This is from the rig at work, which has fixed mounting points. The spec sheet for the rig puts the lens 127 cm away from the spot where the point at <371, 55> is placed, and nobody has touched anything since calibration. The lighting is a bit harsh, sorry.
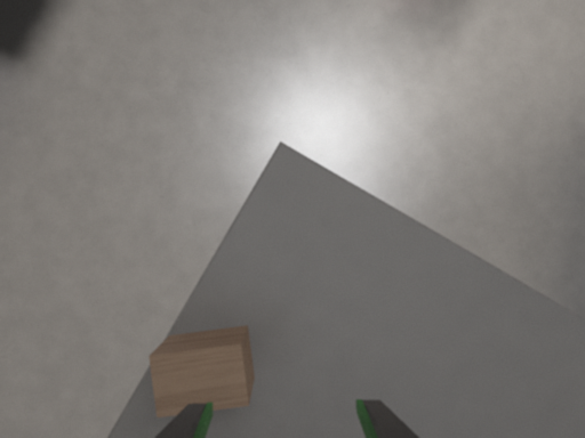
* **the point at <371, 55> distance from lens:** 127 cm
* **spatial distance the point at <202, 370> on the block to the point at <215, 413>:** 7.3 cm
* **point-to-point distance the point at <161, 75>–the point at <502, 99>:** 101.8 cm
